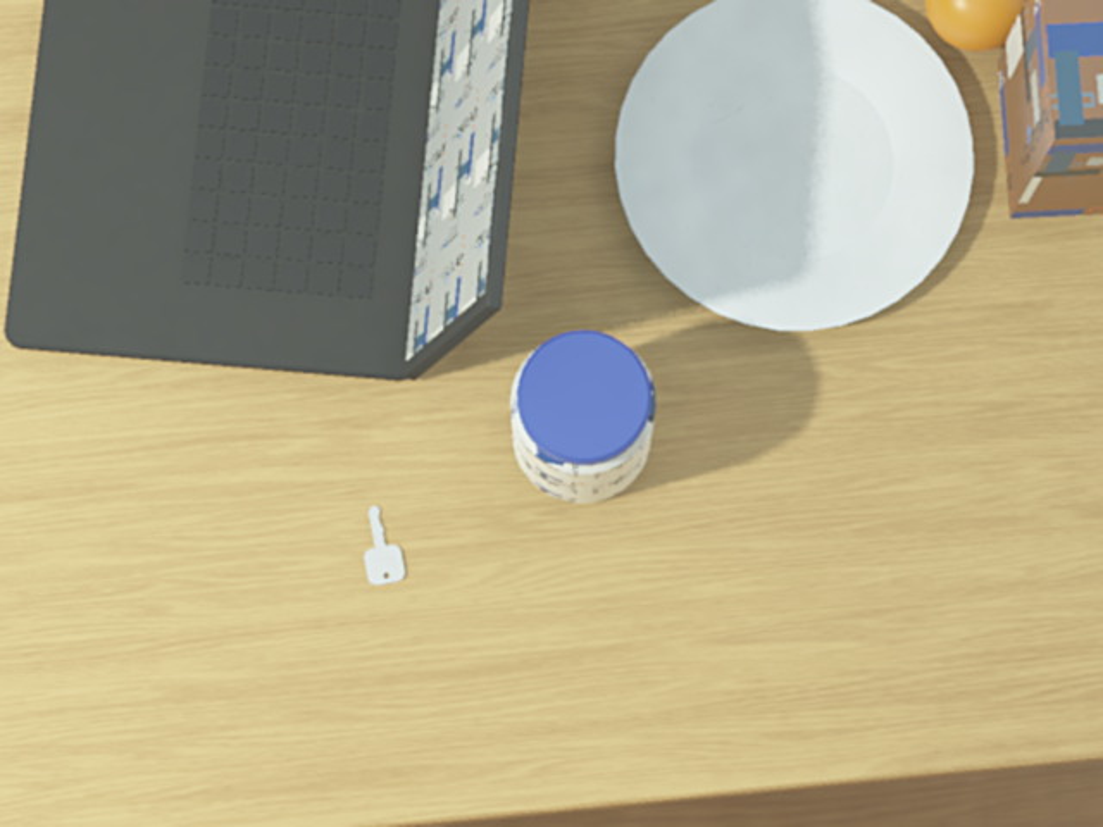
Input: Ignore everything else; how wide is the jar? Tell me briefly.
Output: That'd be about 0.08m.
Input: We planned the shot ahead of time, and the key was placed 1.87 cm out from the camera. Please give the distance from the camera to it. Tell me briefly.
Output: Roughly 1.87m. The 1.87 cm figure must have the wrong number or unit.
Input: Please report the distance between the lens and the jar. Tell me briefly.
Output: I'd say 1.76m.
